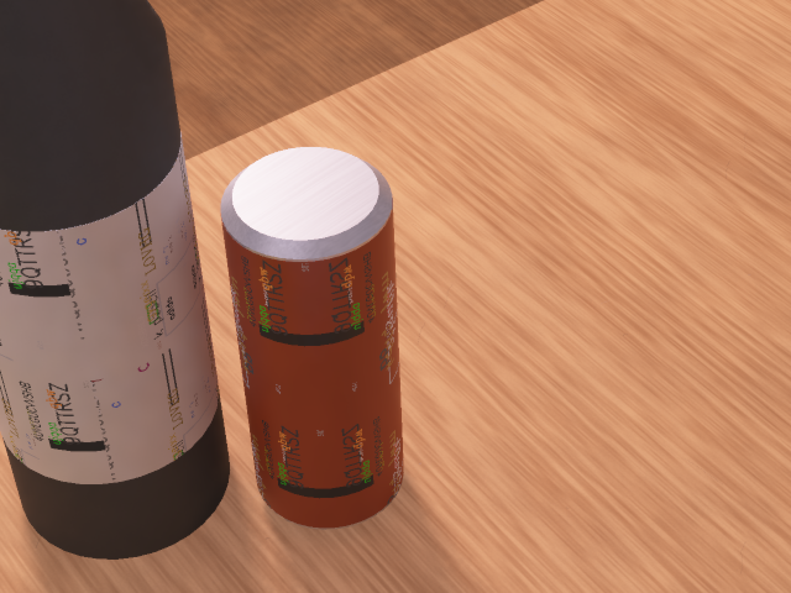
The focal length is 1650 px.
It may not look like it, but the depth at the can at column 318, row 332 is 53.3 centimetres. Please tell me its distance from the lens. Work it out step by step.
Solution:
Distance = 53.3 cm, as given
No estimate is needed, so the answer is 53.3 cm.
